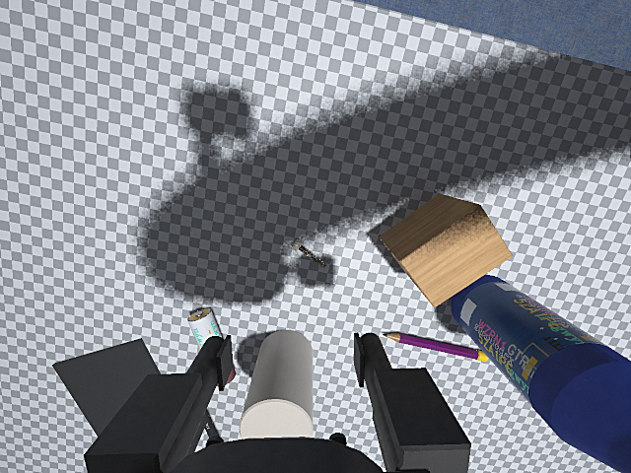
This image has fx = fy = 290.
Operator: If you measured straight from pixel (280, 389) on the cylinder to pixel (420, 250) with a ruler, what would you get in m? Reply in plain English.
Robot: The segment joining pixel (280, 389) on the cylinder and pixel (420, 250) has a length of 0.136 m.
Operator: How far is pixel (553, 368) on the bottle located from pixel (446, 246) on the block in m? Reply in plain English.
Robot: From pixel (553, 368) on the bottle to pixel (446, 246) on the block it is 0.086 m.
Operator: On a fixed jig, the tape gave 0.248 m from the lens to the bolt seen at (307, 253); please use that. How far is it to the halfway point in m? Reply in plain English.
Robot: That comes to 0.124 m.
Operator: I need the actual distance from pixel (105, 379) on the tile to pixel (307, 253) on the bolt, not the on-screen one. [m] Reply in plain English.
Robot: As the crow flies, pixel (105, 379) on the tile to pixel (307, 253) on the bolt is 0.238 m.
